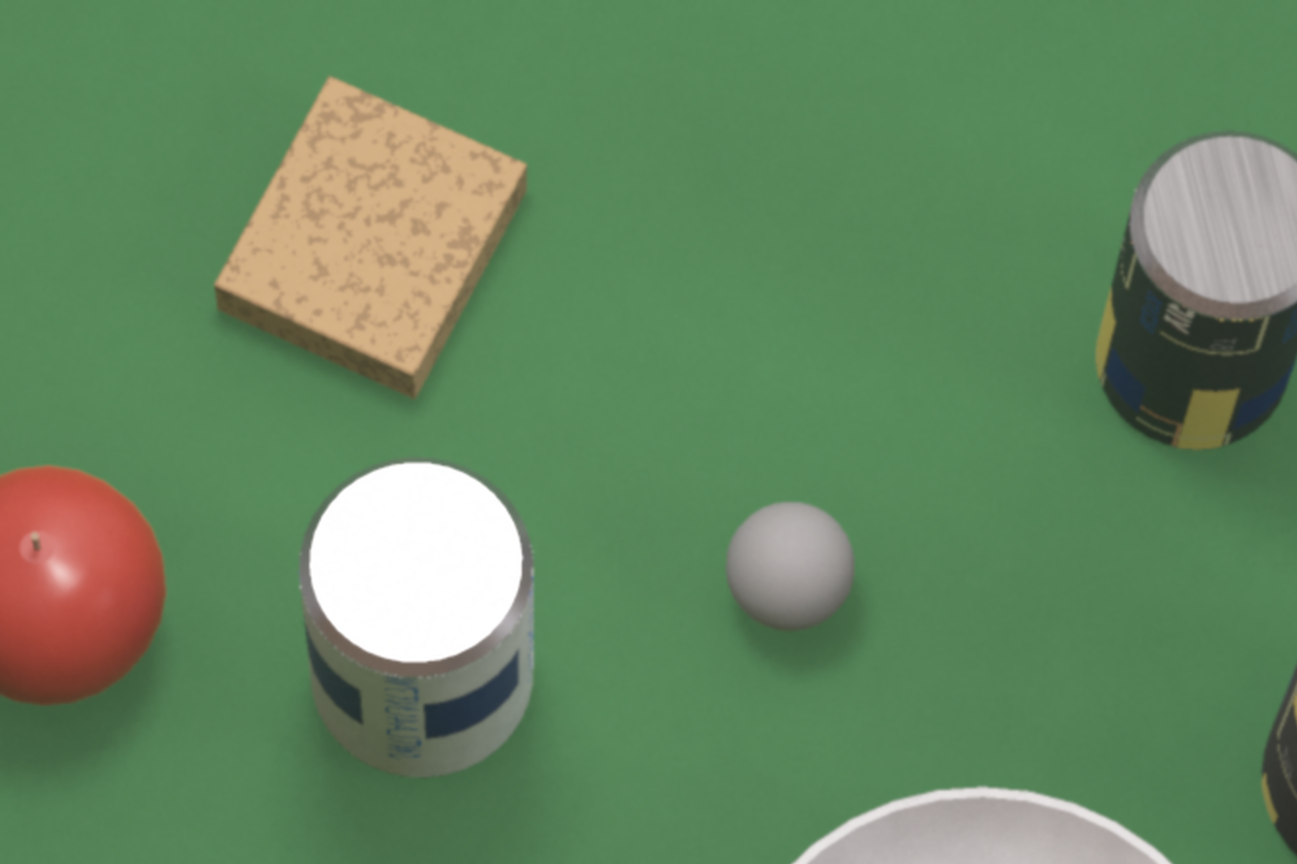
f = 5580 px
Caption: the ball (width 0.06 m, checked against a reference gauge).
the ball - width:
0.06 m.
